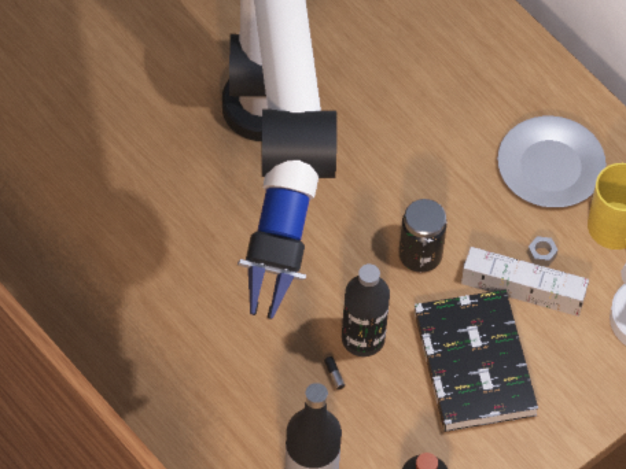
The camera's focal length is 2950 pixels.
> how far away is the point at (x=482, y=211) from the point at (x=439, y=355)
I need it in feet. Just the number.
0.9
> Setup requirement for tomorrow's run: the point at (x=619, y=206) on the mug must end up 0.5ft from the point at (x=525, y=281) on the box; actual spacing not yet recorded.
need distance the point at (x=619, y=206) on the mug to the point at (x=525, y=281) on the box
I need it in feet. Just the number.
0.7
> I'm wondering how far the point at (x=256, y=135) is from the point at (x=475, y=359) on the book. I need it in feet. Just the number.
1.7
